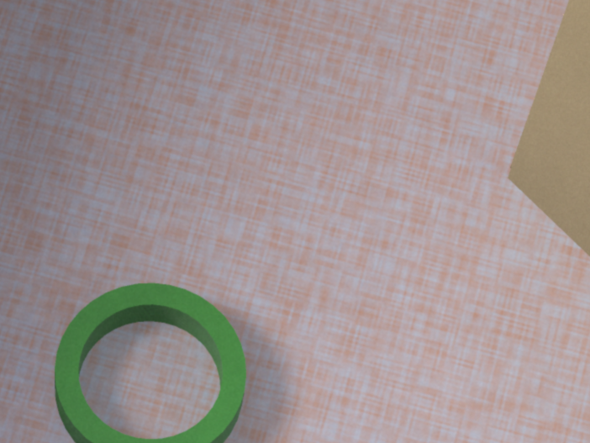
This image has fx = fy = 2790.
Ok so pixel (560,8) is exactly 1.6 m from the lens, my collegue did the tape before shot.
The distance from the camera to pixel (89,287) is 1.51 m.
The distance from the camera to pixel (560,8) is 1.6 m.
